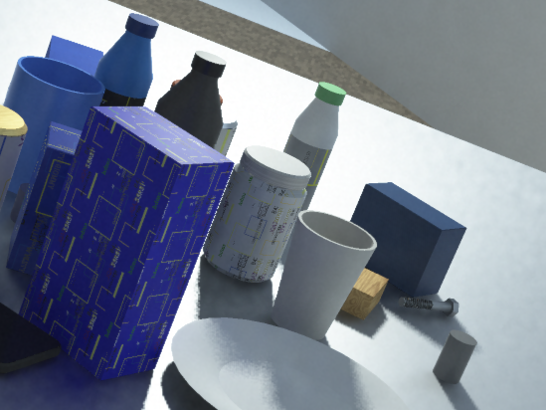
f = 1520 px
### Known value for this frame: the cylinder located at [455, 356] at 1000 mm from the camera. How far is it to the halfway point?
500 mm.

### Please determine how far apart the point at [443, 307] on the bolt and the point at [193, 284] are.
211 mm.

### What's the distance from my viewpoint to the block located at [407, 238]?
1129 mm.

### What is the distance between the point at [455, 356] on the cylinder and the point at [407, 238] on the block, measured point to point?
150 mm.

